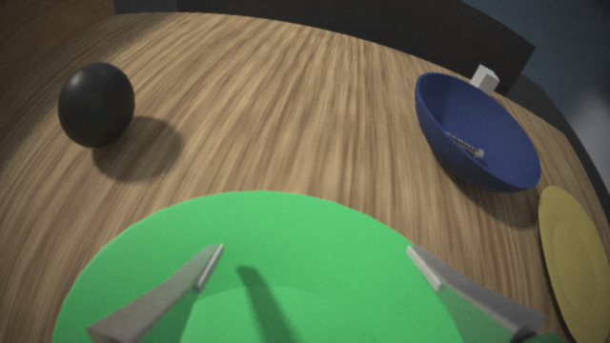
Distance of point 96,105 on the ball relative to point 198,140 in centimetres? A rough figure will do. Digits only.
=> 8
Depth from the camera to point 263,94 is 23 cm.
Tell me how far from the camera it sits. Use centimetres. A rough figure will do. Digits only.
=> 23
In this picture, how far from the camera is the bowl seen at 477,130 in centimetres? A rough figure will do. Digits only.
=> 24
